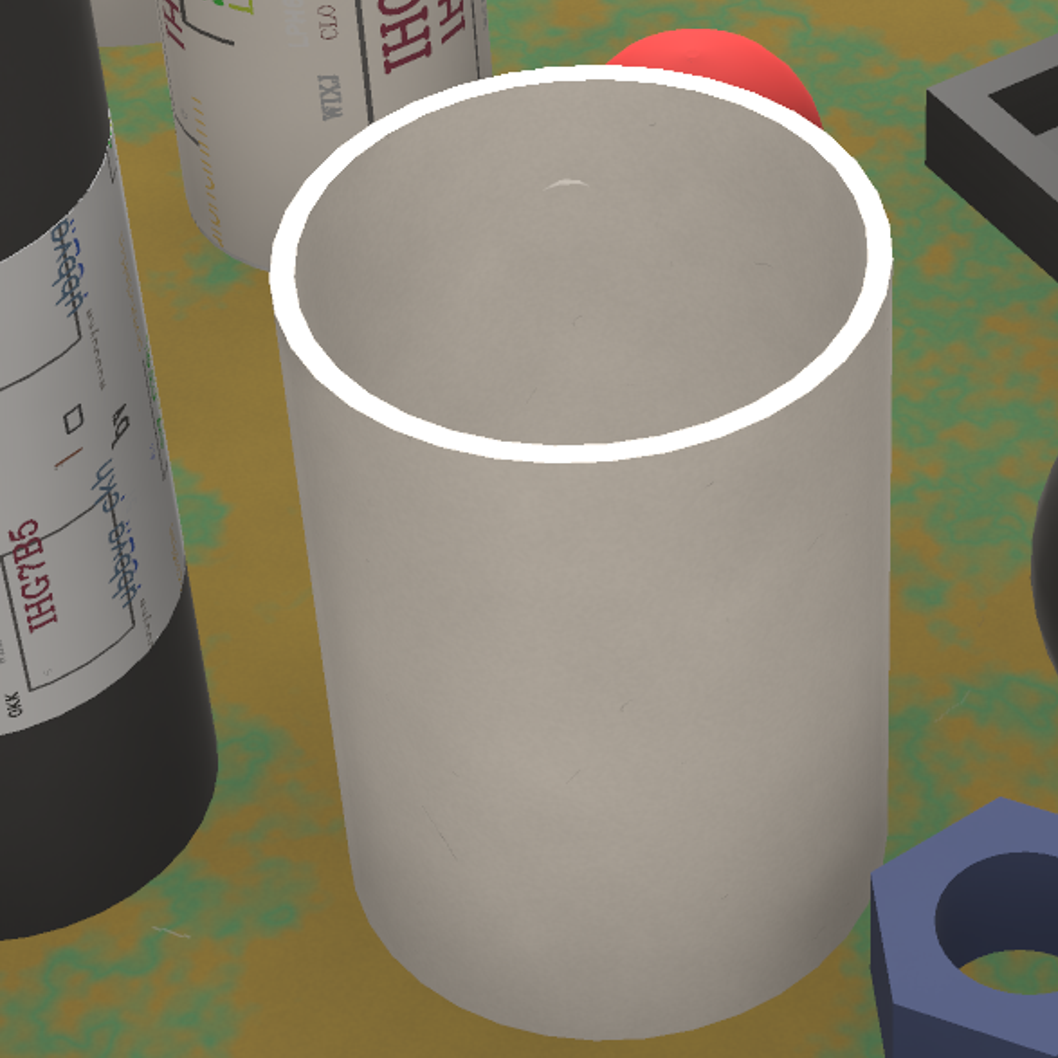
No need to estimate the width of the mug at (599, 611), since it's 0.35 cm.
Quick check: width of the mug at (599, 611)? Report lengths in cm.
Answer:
It looks closer to 7.4 cm, so I'd double-check that 0.35 cm.
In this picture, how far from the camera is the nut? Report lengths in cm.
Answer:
49.8 cm
